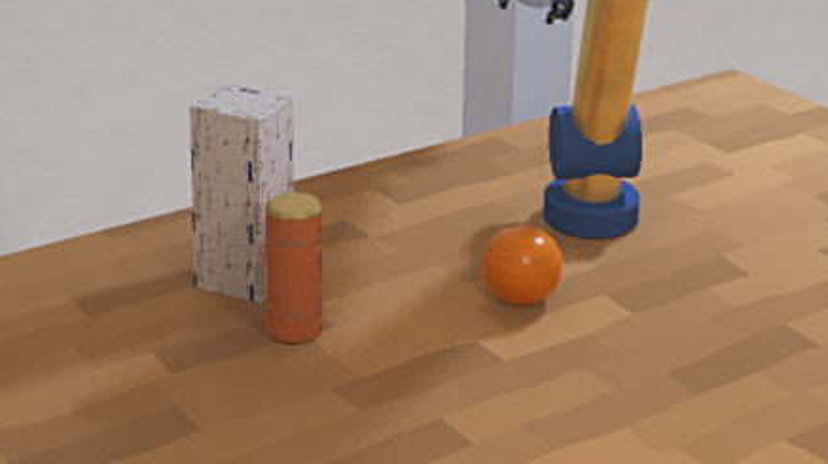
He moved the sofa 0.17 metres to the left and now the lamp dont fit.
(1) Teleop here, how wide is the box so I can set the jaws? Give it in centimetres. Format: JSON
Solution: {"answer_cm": 9}
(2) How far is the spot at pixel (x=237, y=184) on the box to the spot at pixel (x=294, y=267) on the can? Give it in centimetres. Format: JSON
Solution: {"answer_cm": 12}
